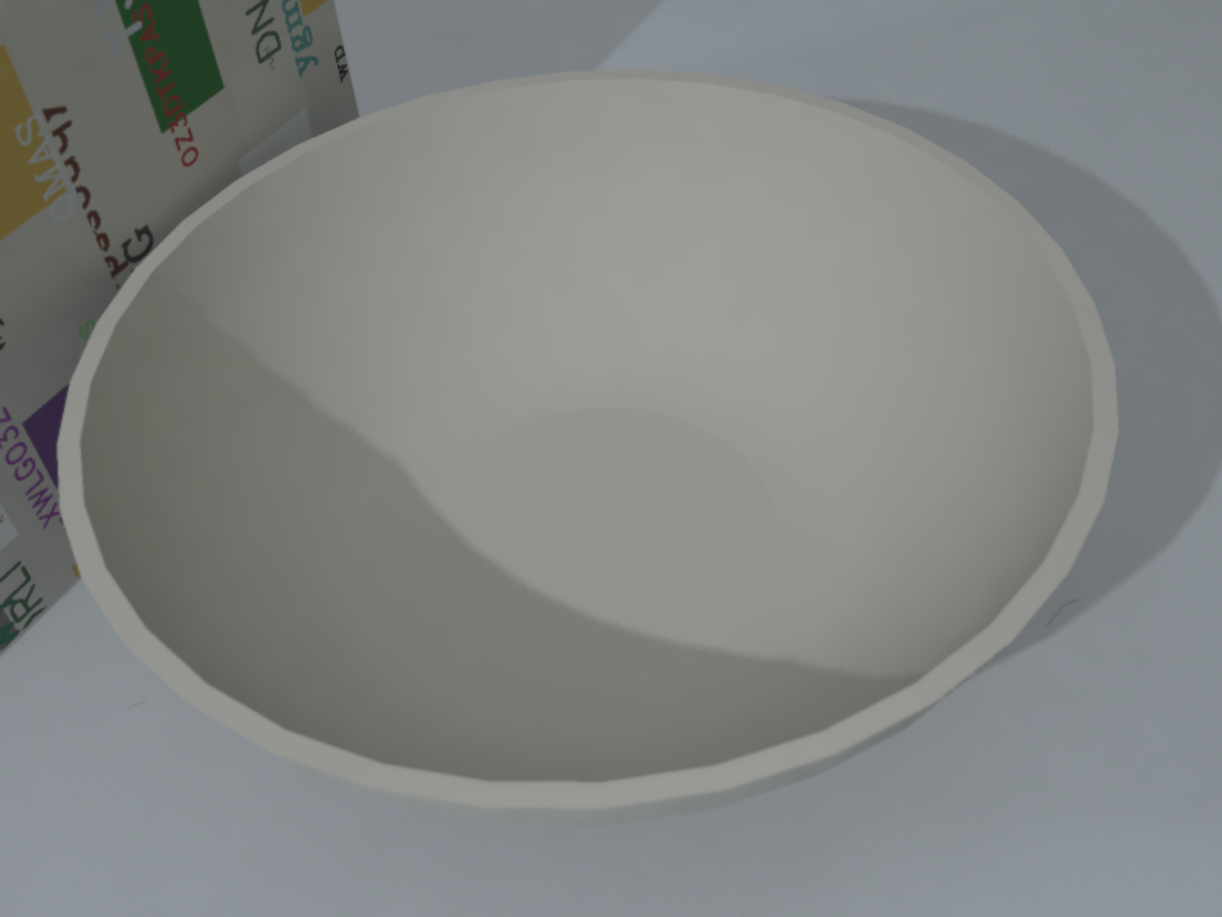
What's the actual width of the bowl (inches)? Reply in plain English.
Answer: The true width of the bowl is 5.4 in.
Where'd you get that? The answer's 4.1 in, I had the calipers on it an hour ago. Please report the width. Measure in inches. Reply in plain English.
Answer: The span of the bowl from edge to edge is 4.1 in.
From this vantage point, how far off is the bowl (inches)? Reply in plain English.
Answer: The z-distance from the camera to the bowl is 6.9 in.
